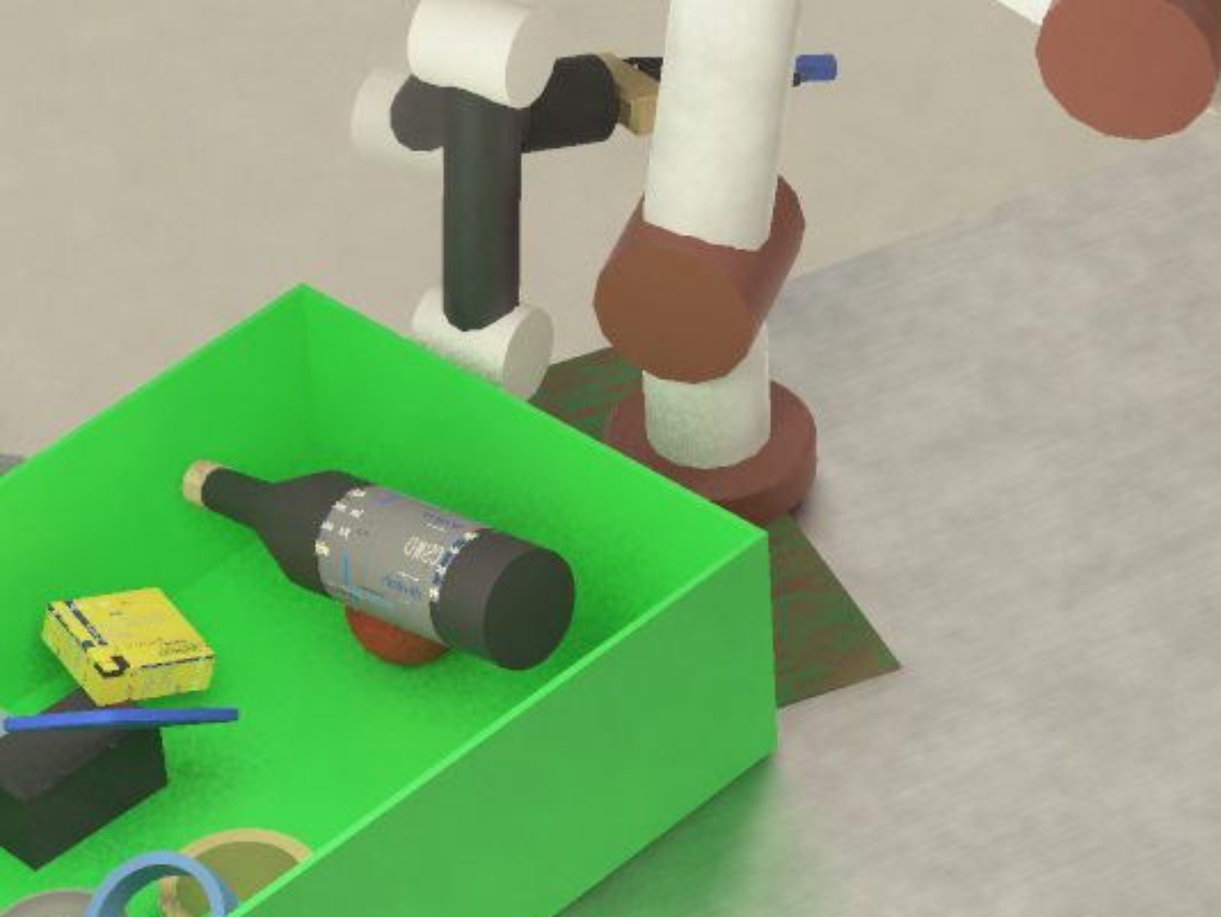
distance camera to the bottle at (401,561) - 3.5 m
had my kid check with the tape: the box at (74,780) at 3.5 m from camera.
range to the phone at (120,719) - 3.4 m
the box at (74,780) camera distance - 3.5 m
